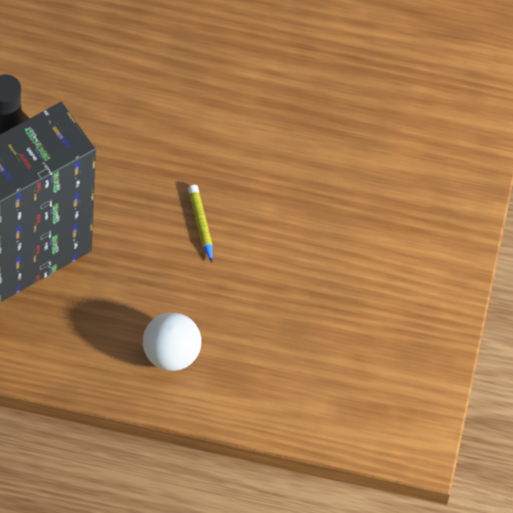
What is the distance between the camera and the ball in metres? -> 3.37 metres
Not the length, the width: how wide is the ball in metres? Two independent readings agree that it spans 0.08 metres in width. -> 0.08 metres
